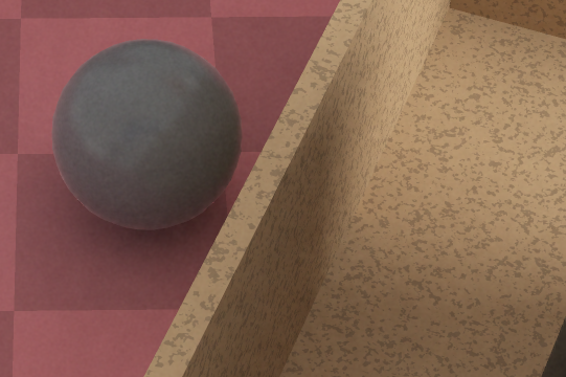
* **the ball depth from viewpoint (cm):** 42.6
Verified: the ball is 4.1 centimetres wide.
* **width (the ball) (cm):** 4.1
